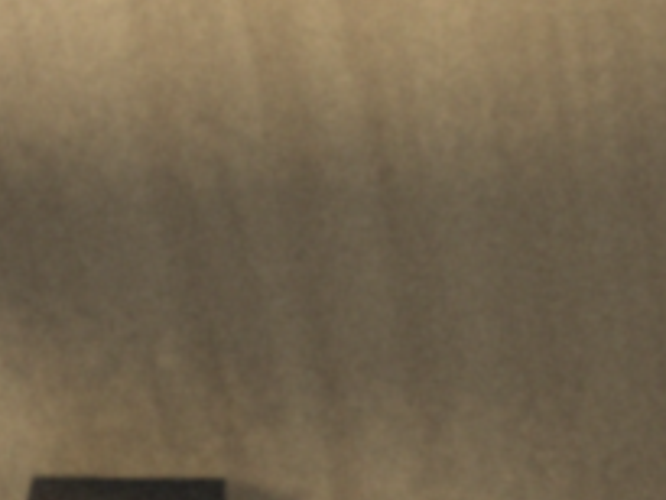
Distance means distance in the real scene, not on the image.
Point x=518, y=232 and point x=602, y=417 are 3.1 centimetres apart.
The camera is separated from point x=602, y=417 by 17.7 centimetres.
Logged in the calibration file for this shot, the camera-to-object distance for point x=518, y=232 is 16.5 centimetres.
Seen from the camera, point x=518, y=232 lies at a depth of 16.5 centimetres.
